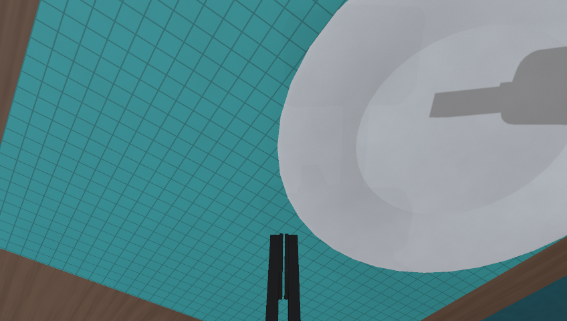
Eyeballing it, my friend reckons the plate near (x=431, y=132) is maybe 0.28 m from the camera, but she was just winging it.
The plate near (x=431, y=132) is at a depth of 0.222 m.
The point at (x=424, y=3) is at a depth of 0.17 m.
